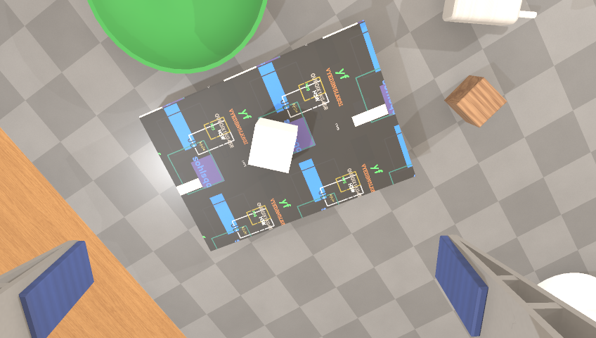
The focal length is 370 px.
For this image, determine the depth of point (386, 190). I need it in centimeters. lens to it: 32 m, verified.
It looks closer to 32 cm, so I'd double-check that 32 m.
